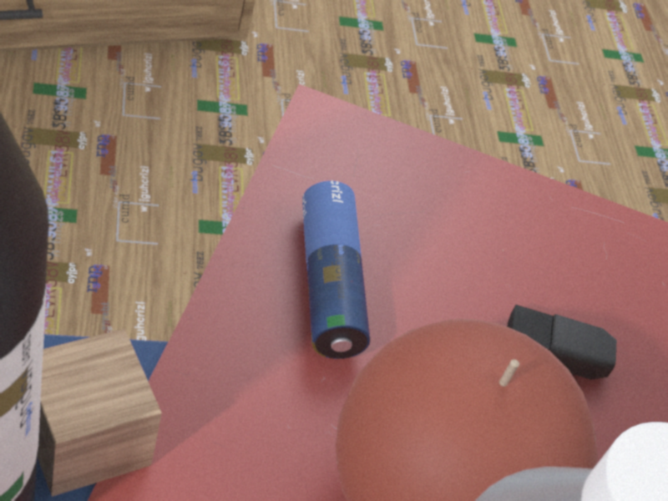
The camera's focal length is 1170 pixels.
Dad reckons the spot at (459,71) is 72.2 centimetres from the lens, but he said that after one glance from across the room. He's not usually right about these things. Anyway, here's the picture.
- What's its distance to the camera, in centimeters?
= 157.9
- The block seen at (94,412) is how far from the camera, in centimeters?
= 35.2
